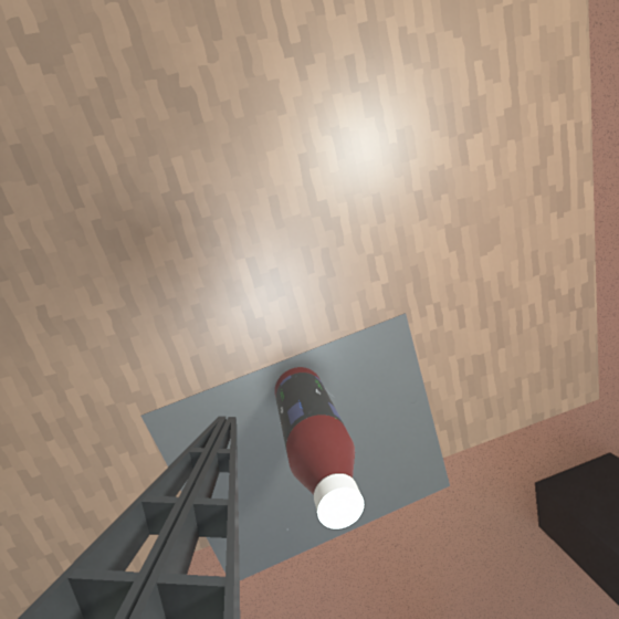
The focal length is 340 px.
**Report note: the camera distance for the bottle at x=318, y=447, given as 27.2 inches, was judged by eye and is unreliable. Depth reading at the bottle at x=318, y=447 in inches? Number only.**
9.8

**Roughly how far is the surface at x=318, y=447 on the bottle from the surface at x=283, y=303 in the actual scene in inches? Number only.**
6.1

